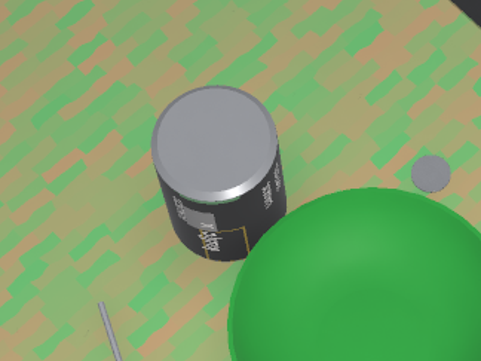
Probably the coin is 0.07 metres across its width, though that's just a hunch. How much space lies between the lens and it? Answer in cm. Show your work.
Actual span ≈ 2.4 cm
Edge pixels: (417, 160), (443, 186)
Apparent span = √((443 - 417)² + (186 - 160)²) = 37 px
Focal length ≈ 1970 px
Distance = focal length · actual span / apparent span = 1970 · 2.4 / 37 = 127.8 cm
